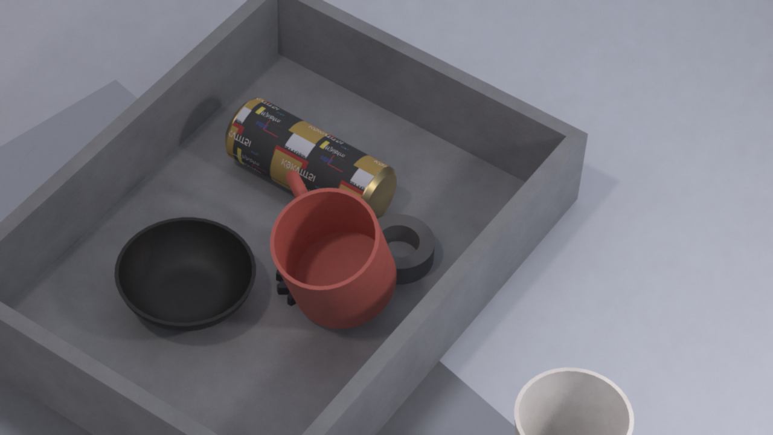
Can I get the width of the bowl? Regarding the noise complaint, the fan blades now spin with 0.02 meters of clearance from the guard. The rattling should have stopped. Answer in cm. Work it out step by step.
Distance from the camera ≈ 147.2 cm
Endpoints: (114, 274), (255, 274)
Apparent size = 255 - 114 = 141 px
Focal length ≈ 1990 px
Actual size = distance from the camera × apparent size / focal length = 147.2 × 141 / 1990 = 10.4 cm
